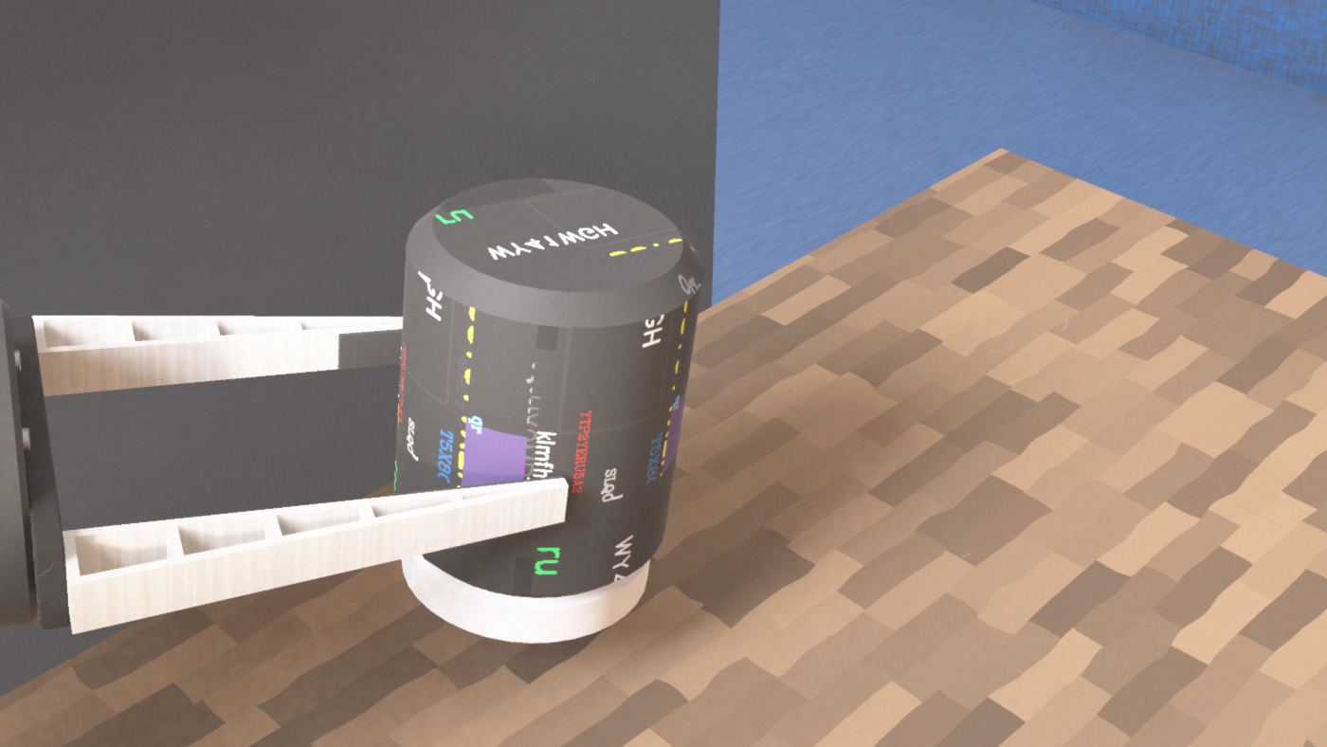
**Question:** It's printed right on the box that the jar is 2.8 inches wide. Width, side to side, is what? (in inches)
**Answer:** 2.8 inches

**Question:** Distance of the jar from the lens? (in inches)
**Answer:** 15.6 inches

